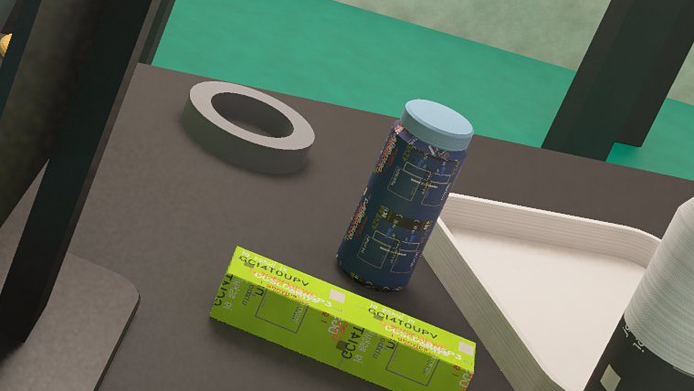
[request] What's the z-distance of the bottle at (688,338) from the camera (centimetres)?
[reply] Approx. 119 cm.
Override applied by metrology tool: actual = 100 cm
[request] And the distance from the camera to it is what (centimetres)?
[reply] 100 cm.
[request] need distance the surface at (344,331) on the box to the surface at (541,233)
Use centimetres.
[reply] Approx. 32 cm.
